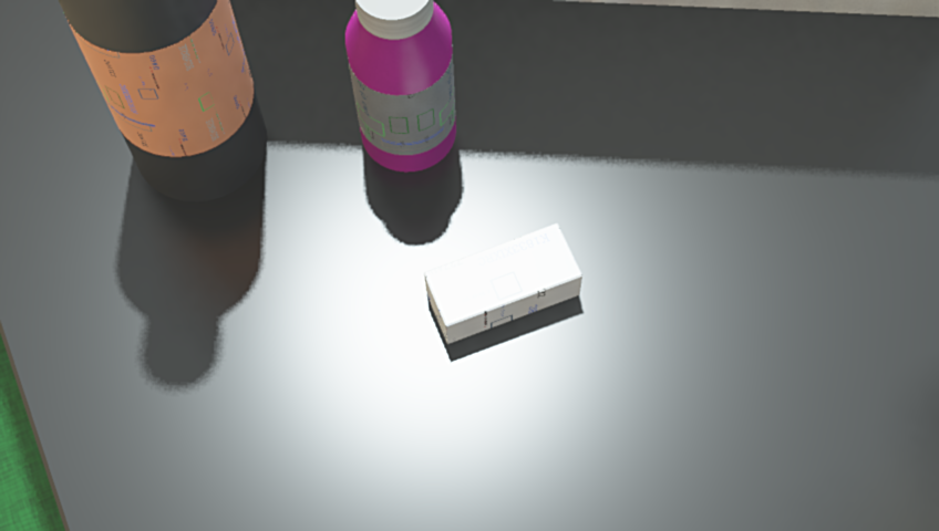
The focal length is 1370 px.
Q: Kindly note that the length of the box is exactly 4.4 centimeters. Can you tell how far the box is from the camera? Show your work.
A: Actual size = 4.4 cm, as given
Edge pixels: (433, 308), (572, 257)
Apparent size = sqrt((572 - 433)**2 + (308 - 257)**2) = 148 px
Depth = focal length * actual size / apparent size = 1370 * 4.4 / 148 = 40.7 cm
